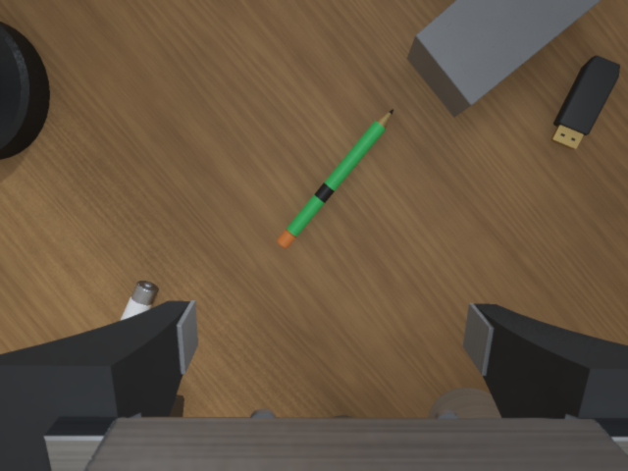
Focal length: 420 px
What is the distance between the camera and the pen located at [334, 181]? The distance between the lens and the pen located at [334, 181] is 0.25 metres.
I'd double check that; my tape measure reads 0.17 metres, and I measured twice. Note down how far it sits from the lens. The pen located at [334, 181] has a depth from the camera of 0.17 metres.
